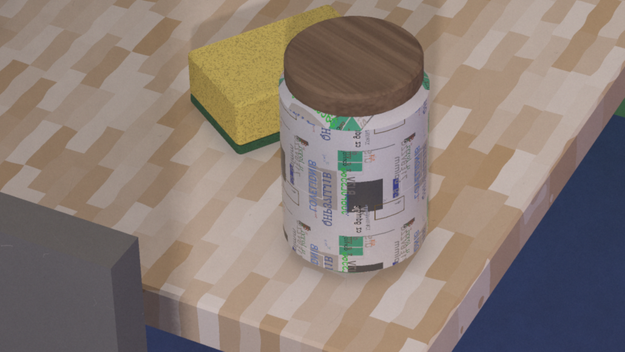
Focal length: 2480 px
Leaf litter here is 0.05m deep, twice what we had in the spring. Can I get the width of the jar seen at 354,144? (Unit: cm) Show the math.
Depth ≈ 131.7 cm
Opposite edges: (280, 144), (428, 144)
Size in the image = 428 - 280 = 148 px
Real size = depth * size in the image / focal length = 131.7 * 148 / 2480 = 7.9 cm
